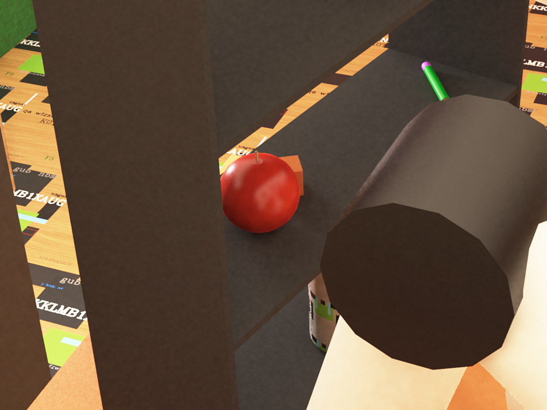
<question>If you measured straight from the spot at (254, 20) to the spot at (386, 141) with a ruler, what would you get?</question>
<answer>Roughly 234 mm</answer>
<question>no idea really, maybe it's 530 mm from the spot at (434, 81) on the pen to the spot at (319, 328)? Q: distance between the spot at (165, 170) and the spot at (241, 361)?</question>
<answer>Roughly 367 mm</answer>
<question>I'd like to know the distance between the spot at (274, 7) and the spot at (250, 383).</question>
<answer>Roughly 369 mm</answer>
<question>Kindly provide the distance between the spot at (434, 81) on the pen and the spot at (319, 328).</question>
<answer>Roughly 284 mm</answer>
